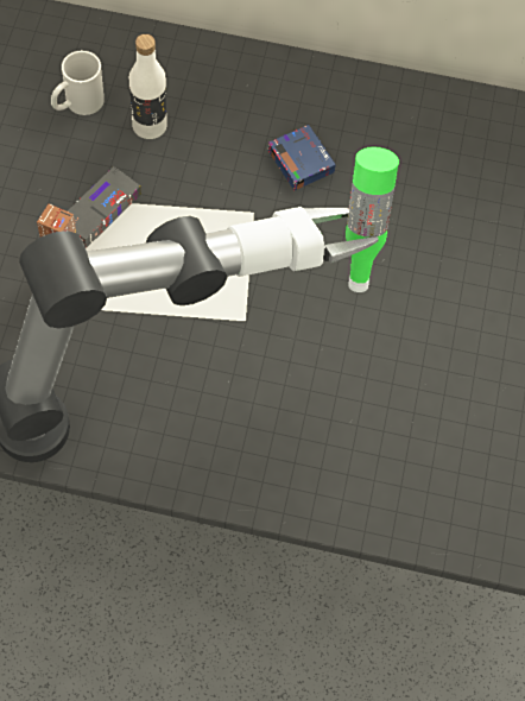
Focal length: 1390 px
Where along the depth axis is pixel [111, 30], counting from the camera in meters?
2.48 meters.
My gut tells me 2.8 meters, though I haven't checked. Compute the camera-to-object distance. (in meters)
2.48 meters.
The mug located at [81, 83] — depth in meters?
2.32 meters.
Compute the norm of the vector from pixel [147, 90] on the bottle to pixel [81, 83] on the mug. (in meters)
0.13 meters.
